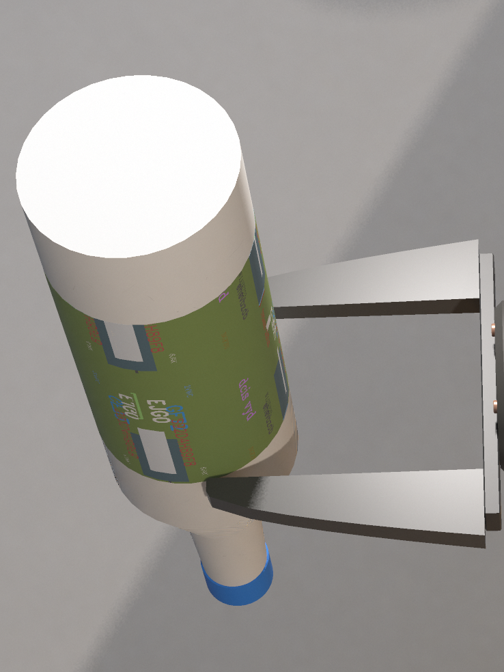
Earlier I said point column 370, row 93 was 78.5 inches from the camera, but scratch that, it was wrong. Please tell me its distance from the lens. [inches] about 82.6 inches
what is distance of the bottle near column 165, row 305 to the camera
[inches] about 30.9 inches
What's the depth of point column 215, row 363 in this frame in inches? about 32.4 inches
